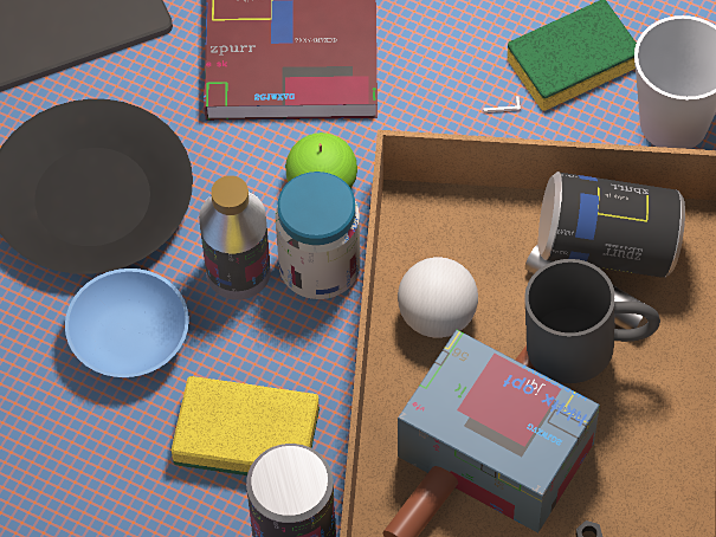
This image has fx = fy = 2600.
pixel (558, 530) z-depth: 2.09 metres
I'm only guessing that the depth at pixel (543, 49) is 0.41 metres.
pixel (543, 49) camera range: 2.29 metres
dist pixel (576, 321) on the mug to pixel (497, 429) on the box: 0.14 metres
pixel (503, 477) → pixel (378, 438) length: 0.14 metres
